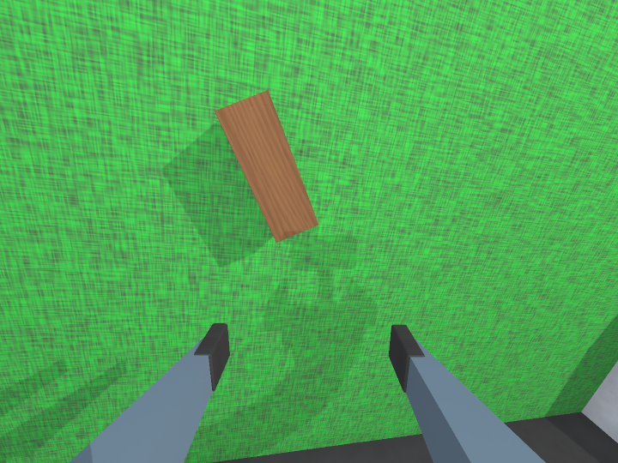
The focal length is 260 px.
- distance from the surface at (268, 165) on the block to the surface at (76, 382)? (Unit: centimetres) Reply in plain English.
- In the real scene, the surface at (268, 165) on the block and the surface at (76, 382) are separated by 40.2 cm, point to point.
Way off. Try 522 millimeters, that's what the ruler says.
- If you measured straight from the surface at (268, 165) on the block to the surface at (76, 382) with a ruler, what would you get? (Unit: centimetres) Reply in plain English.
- A string stretched from the surface at (268, 165) on the block to the surface at (76, 382) would measure 52.2 cm.
